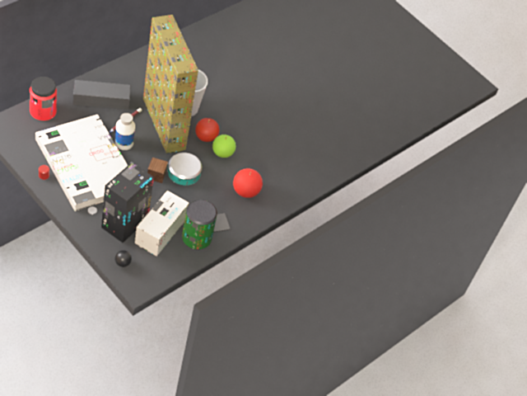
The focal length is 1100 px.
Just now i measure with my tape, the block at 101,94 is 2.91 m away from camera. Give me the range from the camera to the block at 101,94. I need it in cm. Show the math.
Depth ≈ 291.0 cm (given)
Answer: 291.0 cm
